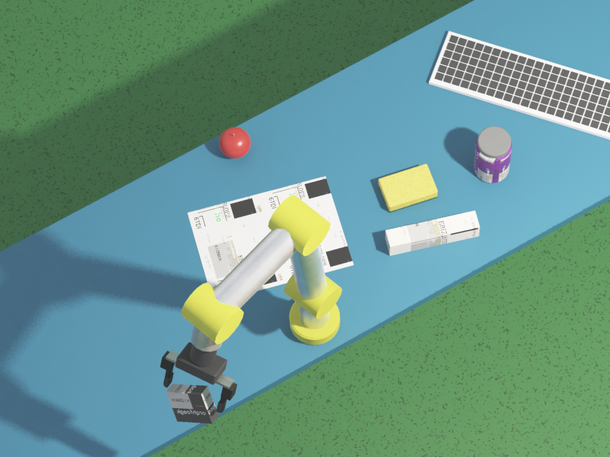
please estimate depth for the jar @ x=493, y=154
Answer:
~15.6 feet
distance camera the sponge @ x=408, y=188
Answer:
~15.9 feet
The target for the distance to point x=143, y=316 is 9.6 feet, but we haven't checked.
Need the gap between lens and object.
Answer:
~15.6 feet
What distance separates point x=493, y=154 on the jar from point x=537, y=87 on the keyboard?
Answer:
~0.9 feet
